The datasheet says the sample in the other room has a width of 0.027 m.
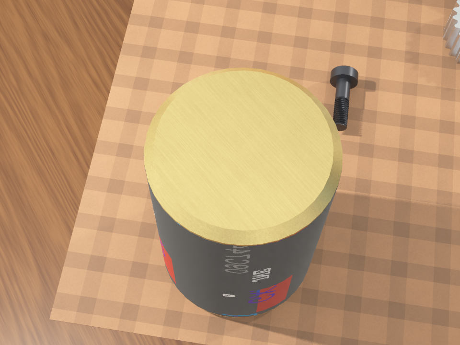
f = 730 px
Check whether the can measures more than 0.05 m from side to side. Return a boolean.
True
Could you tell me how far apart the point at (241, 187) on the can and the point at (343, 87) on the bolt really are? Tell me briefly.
Roughly 0.155 m.
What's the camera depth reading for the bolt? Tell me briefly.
0.396 m, roughly.
